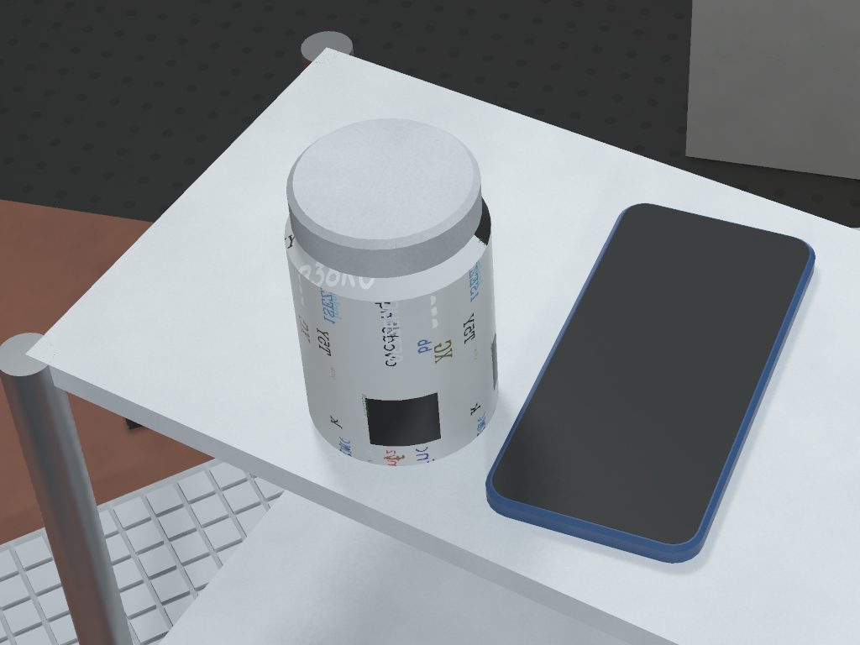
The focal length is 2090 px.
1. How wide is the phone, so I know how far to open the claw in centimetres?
6.9
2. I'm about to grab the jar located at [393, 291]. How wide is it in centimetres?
5.9
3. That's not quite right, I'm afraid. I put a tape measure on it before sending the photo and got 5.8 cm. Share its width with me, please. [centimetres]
5.8
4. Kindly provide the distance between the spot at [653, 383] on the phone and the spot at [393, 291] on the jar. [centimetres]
10.6
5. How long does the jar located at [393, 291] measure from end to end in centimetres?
10.4
